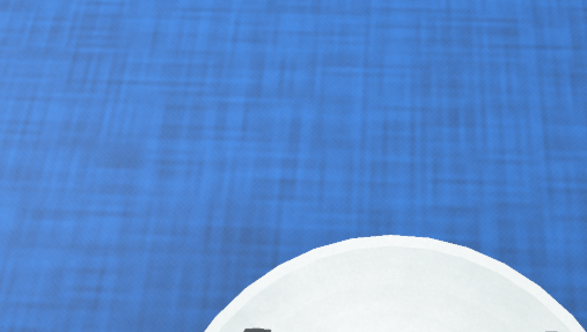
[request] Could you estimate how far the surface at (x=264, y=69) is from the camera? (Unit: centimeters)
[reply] 22.3
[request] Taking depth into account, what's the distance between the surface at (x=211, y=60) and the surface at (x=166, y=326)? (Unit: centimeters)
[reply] 9.2
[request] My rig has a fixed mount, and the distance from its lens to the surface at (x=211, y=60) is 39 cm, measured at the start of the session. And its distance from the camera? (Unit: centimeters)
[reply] 39
